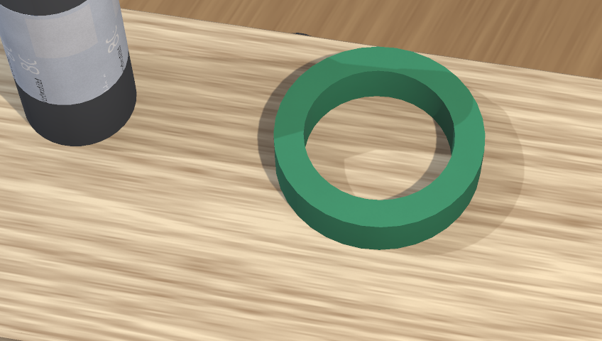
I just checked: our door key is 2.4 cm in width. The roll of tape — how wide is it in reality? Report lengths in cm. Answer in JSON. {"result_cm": 10.5}
